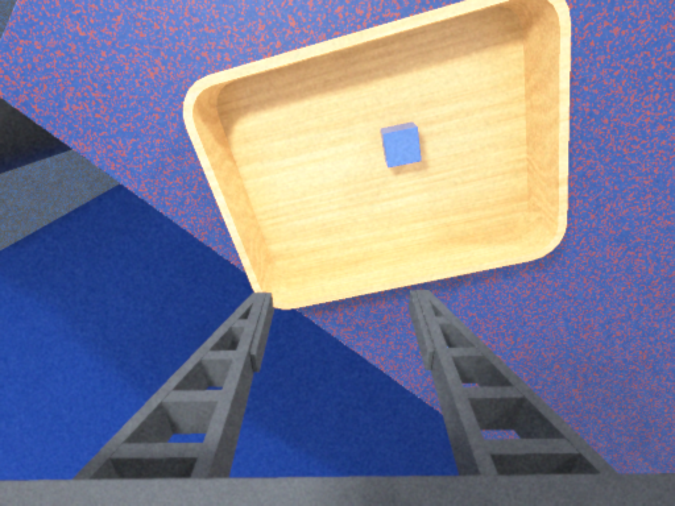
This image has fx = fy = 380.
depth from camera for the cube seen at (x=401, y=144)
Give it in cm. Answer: 29.4 cm
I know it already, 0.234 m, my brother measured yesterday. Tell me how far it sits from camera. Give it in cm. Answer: 23.4 cm
